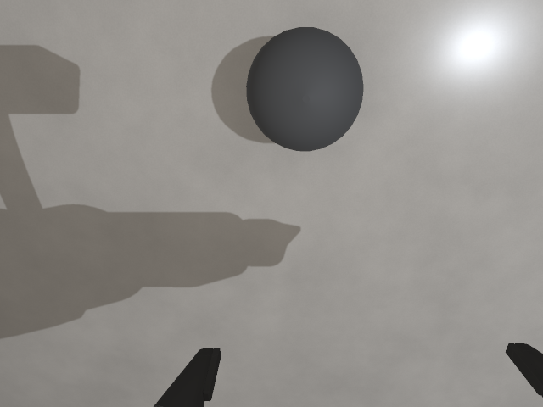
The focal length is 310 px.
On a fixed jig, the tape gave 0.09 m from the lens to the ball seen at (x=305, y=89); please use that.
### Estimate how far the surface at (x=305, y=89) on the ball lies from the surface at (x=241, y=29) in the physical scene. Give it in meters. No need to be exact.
0.05

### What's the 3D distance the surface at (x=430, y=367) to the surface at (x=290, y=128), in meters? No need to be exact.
0.18

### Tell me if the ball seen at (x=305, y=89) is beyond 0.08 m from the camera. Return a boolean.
true

